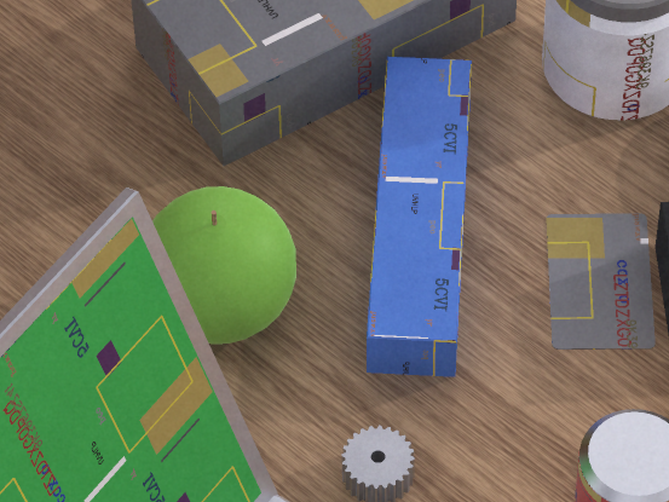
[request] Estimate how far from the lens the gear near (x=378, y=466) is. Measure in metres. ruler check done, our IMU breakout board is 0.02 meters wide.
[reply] 1.61
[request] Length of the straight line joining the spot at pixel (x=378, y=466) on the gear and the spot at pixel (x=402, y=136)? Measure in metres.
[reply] 0.2
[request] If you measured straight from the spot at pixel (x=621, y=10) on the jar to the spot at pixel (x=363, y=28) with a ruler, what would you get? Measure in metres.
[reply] 0.14
